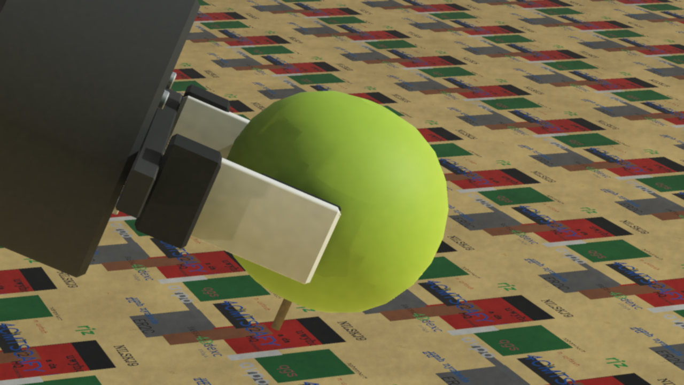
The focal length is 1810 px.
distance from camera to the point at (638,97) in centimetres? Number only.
205
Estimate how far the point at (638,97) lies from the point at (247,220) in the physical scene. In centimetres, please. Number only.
164
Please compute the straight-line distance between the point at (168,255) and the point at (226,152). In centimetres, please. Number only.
93
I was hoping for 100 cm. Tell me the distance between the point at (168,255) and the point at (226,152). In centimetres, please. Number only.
93
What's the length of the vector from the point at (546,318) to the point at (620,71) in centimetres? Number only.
90
